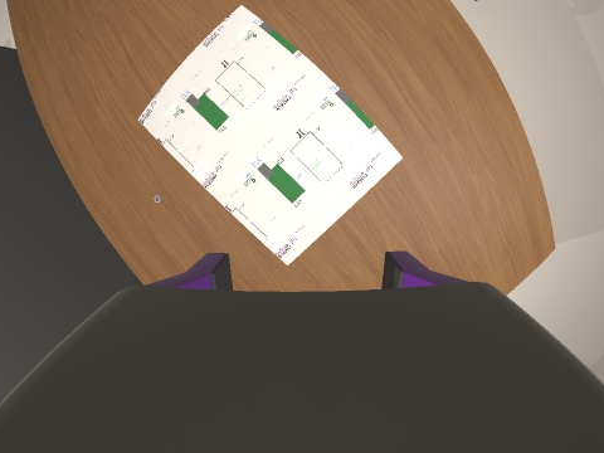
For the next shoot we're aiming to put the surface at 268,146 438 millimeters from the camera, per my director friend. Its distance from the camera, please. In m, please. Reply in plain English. Along the camera's viewing axis, the surface at 268,146 is 0.316 m out.
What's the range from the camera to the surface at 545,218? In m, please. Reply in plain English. Along the camera's viewing axis, the surface at 545,218 is 0.336 m out.
